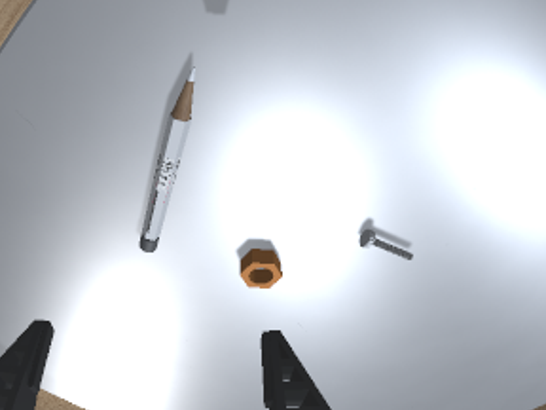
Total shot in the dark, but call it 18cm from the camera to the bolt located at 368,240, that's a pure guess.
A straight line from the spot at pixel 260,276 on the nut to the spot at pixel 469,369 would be 23.2cm long.
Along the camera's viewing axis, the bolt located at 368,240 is 20.5cm out.
